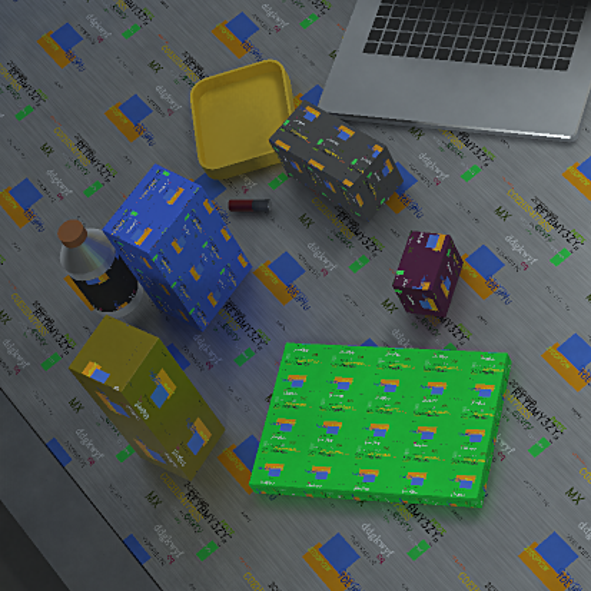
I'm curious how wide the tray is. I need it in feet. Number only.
0.4

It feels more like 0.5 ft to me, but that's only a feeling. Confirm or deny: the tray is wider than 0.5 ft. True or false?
false

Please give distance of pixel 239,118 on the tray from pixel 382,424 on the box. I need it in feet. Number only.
1.6

